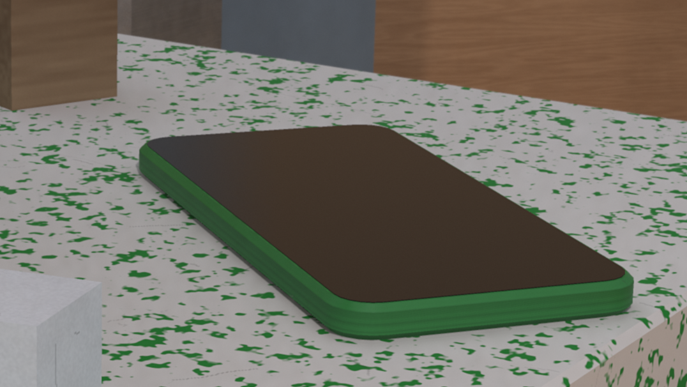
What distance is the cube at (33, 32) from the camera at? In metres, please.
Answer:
0.691 m
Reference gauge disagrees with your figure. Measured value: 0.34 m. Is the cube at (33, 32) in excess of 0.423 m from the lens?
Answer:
no
